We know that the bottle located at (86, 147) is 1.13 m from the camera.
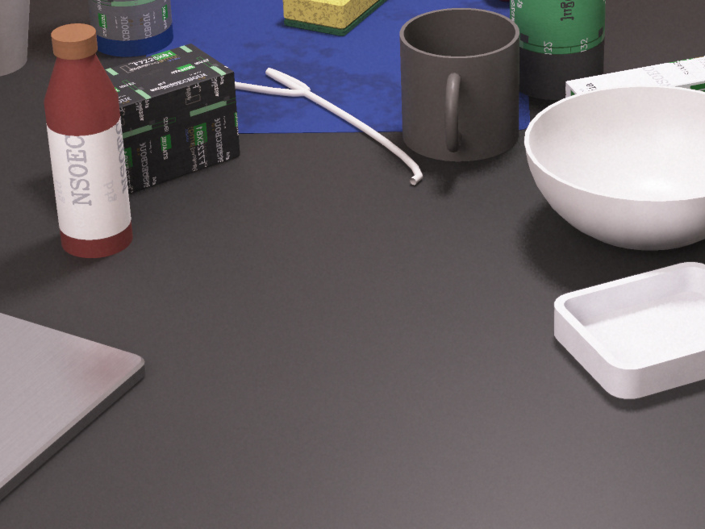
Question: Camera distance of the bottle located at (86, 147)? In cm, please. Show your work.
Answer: Distance from the camera ~ 113.0 cm (given)
Answer: 113.0 cm
